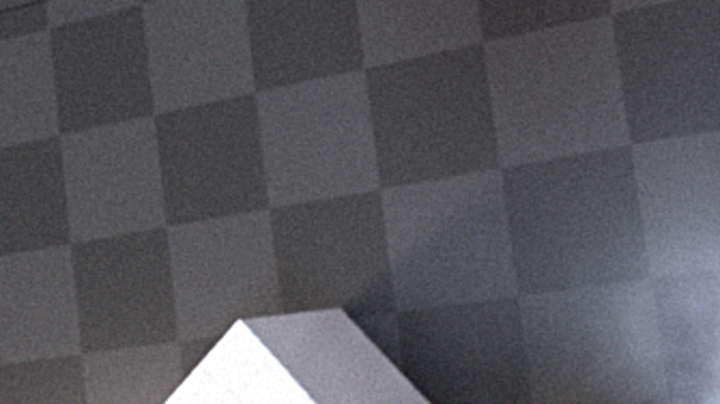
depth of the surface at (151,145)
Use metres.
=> roughly 0.32 meters
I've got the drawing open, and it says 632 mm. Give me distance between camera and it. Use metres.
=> 0.632 meters
